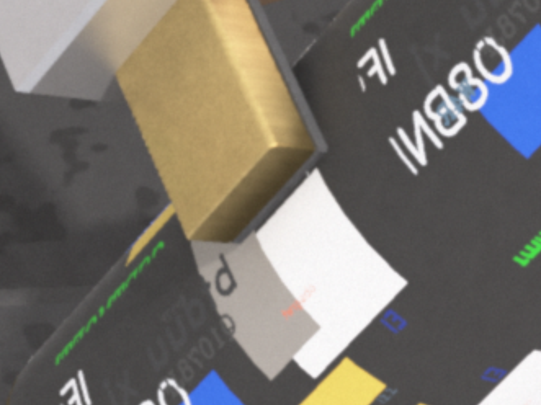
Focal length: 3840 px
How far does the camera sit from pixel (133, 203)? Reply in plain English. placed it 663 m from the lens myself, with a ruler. Roughly 663 mm. The 663 m figure must have the wrong number or unit.
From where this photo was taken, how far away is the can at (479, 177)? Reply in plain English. The can at (479, 177) sits about 450 mm away.
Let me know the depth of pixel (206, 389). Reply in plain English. It's 479 mm away.
